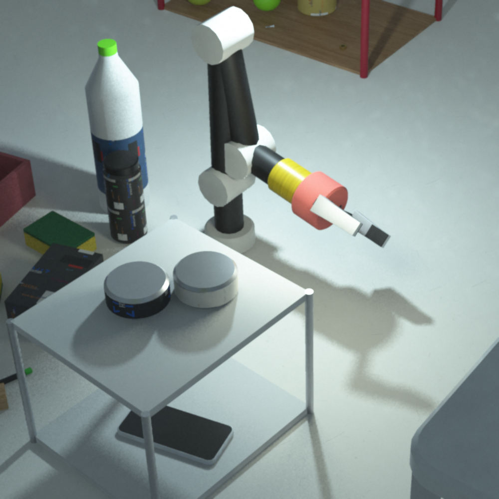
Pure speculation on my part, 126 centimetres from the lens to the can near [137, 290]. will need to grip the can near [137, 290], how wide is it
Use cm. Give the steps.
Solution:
Distance from the camera ≈ 161.3 cm
Edge pixels: (105, 293), (170, 287)
Apparent size = √((170 − 105)² + (293 − 287)²) = 65 px
Focal length ≈ 1260 px
Actual size = distance from the camera × apparent size / focal length = 161.3 × 65 / 1260 = 8.3 cm
